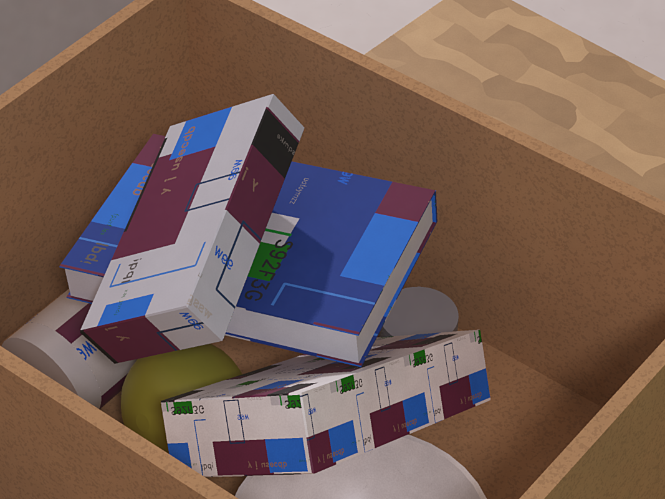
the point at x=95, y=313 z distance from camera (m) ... 1.01
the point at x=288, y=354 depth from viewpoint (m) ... 1.18
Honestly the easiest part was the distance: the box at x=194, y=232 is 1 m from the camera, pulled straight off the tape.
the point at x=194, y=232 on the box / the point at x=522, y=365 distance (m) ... 0.27
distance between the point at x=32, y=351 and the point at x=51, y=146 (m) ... 0.12
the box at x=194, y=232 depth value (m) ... 1
